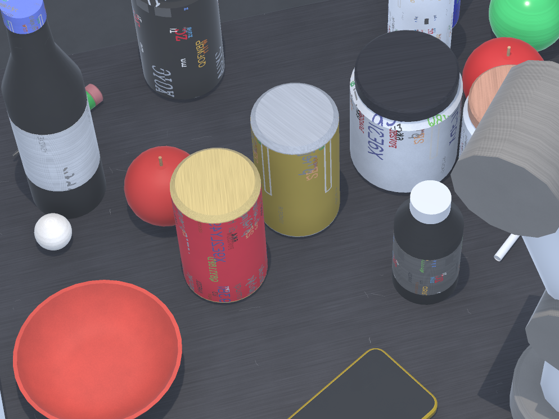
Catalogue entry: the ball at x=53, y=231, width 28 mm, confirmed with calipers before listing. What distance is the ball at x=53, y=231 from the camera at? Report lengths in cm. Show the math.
Real size = 2.8 cm (your figure)
Edges: (34, 231), (71, 231)
Apparent size = 71 - 34 = 37 px
Focal length ≈ 1650 px
Distance = focal length × real size / apparent size = 1650 × 2.8 / 37 = 124.9 cm
